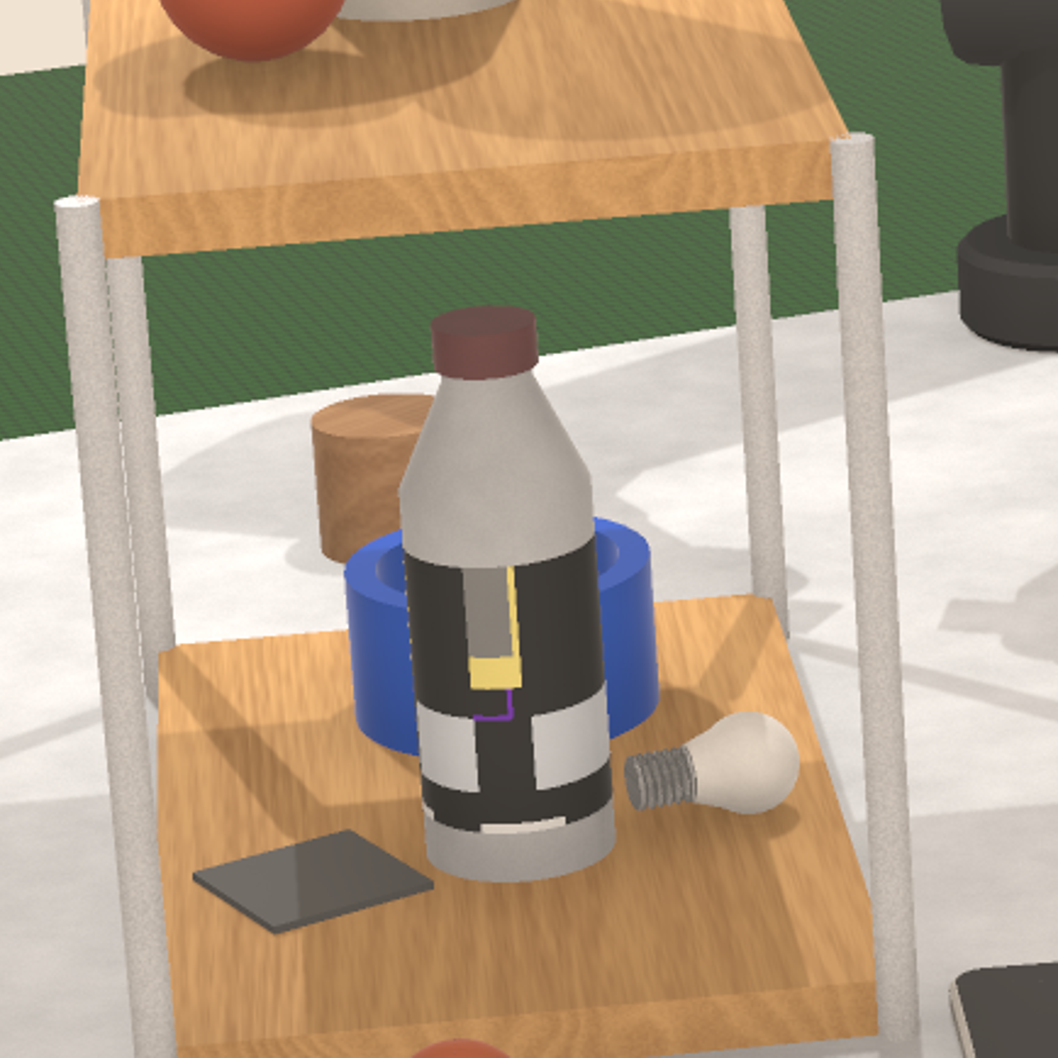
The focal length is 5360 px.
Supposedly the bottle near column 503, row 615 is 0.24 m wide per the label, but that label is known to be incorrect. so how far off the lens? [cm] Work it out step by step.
True size ≈ 5.4 cm
Opposite edges: (409, 600), (598, 586)
Size in pixels = √((598 − 409)² + (600 − 586)²) = 190 px
Distance = focal length × true size ÷ size in pixels = 5360 × 5.4 ÷ 190 = 152.3 cm
